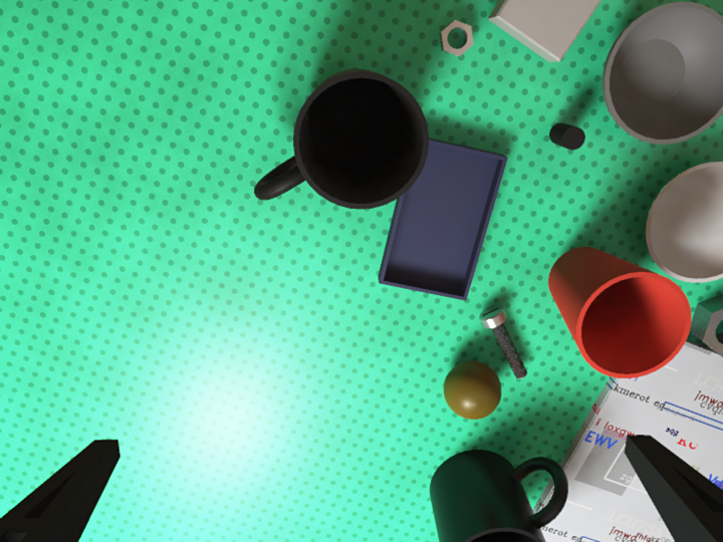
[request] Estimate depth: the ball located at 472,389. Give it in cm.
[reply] 45.3 cm.
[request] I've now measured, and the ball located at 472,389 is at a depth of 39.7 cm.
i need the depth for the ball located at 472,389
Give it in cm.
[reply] 39.7 cm.
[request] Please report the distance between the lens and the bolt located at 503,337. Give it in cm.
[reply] 41.1 cm.
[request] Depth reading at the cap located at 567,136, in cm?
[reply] 36 cm.
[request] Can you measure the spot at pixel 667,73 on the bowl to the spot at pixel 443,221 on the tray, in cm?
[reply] 15.4 cm.
